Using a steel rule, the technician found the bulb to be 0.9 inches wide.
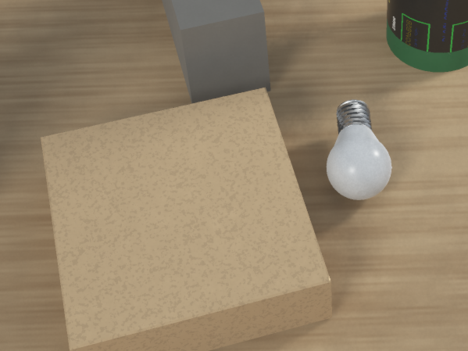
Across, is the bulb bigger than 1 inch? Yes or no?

no

